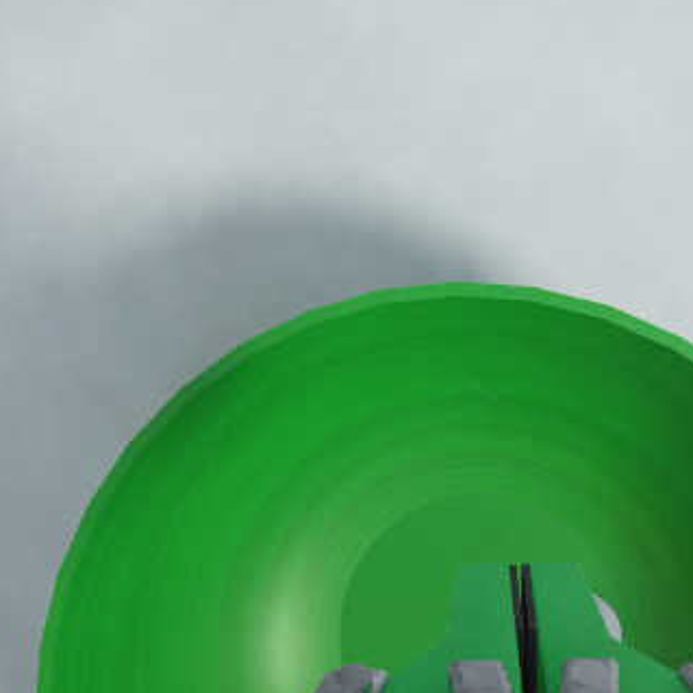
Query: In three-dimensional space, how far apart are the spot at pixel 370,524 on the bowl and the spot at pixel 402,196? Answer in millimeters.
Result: 91 millimetres
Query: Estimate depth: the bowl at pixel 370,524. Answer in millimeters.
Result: 291 millimetres
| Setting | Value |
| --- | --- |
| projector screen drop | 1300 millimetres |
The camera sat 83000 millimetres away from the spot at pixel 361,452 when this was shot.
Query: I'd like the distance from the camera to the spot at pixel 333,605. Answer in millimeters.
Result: 294 millimetres
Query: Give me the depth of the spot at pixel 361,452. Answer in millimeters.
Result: 83000 millimetres can't be right. It looks like about 282 millimetres.
